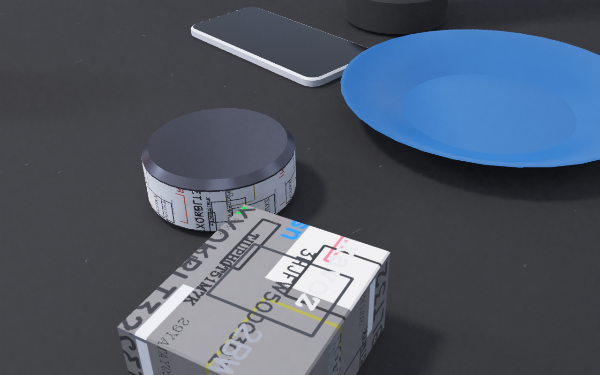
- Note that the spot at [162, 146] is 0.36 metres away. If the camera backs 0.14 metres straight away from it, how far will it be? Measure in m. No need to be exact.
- Going by the figure you gave, it's 0.5 metres.
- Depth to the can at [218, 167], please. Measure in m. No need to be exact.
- 0.34 metres from the camera.
